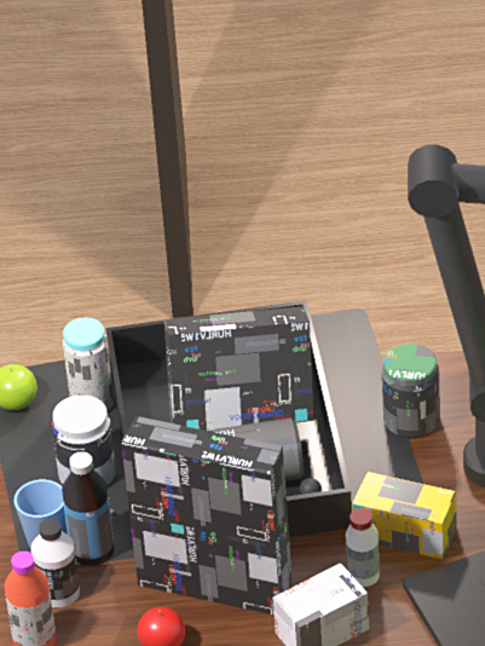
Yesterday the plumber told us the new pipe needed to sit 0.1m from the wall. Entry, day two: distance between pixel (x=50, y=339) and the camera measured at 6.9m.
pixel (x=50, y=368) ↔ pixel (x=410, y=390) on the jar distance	0.6m
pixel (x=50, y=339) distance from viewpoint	6.9m
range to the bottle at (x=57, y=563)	5.2m
